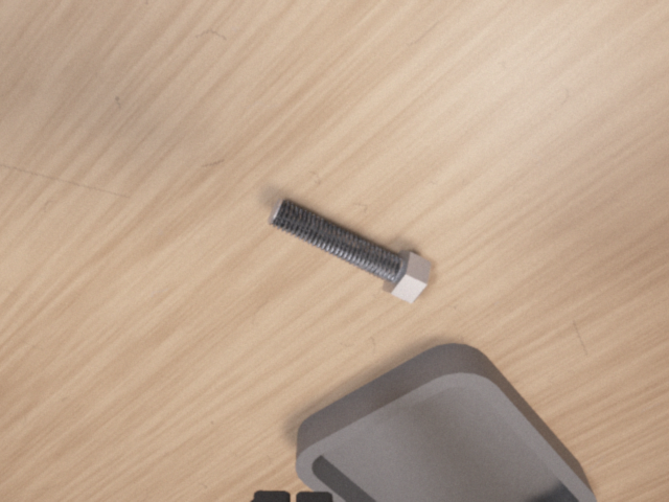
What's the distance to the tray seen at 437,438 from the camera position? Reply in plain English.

The tray seen at 437,438 has a depth from the camera of 252 mm.

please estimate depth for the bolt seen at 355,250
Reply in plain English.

The bolt seen at 355,250 sits 193 mm from the camera.

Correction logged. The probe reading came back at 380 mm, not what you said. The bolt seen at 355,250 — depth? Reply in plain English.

The distance between the lens and the bolt seen at 355,250 is 380 mm.

